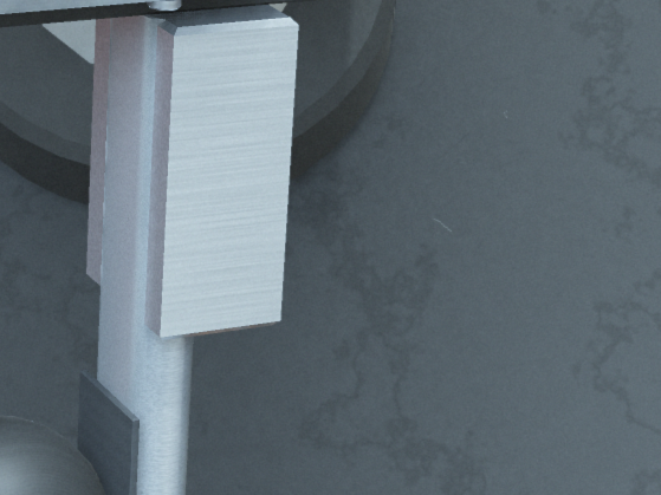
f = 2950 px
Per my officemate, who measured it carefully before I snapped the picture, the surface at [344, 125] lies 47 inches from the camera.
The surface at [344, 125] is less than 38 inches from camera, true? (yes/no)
no
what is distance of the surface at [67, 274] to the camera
about 46 inches
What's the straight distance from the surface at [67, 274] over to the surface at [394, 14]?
about 7 inches
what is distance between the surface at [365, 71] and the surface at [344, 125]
about 1 inch
